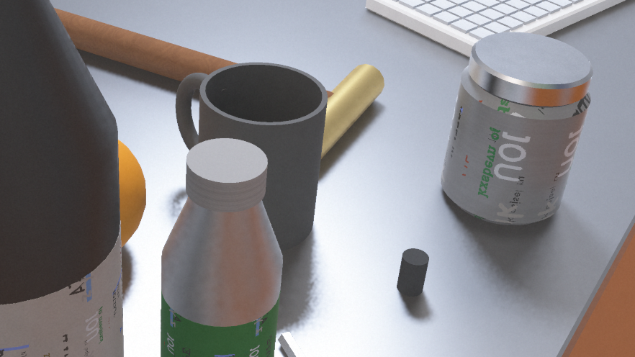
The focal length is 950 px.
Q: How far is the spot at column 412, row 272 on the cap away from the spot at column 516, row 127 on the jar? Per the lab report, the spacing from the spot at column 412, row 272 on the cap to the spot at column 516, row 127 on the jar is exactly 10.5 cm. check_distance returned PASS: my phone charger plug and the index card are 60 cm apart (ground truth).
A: 10.5 cm
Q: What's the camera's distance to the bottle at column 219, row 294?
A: 35.3 cm
